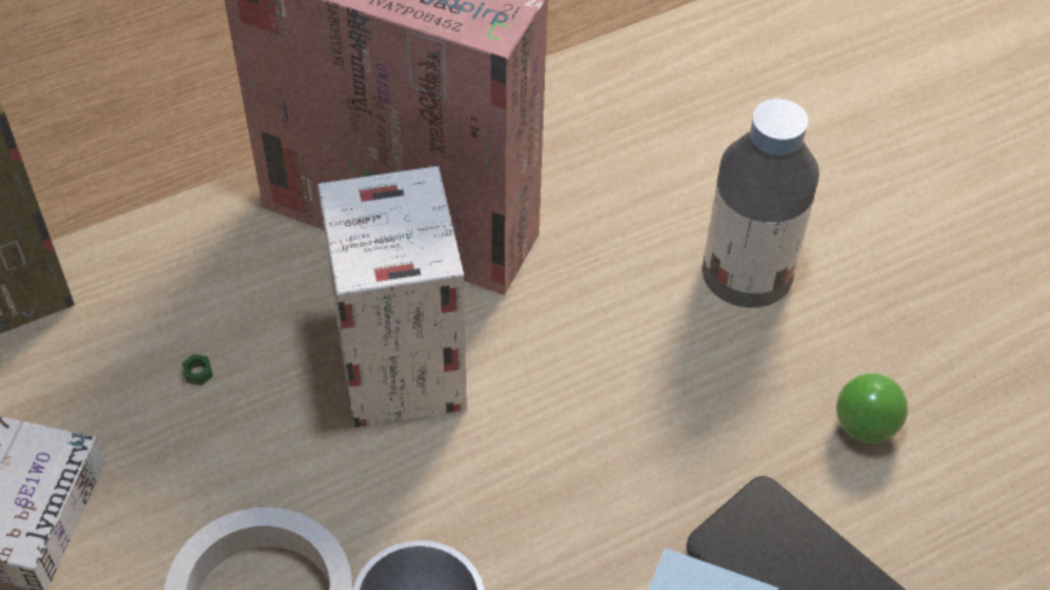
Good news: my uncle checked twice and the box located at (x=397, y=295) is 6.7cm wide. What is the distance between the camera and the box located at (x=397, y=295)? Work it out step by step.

Physical size ≈ 6.7 cm (from the question)
Endpoints: (336, 305), (463, 287)
Size in the image = √((463 − 336)² + (305 − 287)²) = 128 px
Focal length ≈ 1570 px
Distance from the camera = focal length × physical size ÷ size in the image = 1570 × 6.7 ÷ 128 = 82.2 cm
